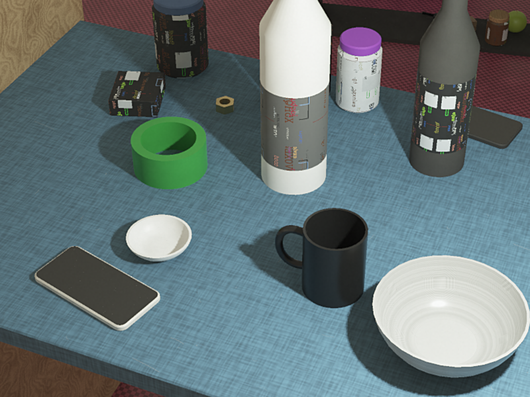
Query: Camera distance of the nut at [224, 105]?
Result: 1.56 meters.
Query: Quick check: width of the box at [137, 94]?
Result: 0.08 meters.
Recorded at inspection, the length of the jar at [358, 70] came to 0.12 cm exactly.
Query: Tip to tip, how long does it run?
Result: That 0.12 cm doesn't fit this picture. I'd estimate 0.12 meters.
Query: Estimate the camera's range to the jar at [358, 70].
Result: 1.51 meters.
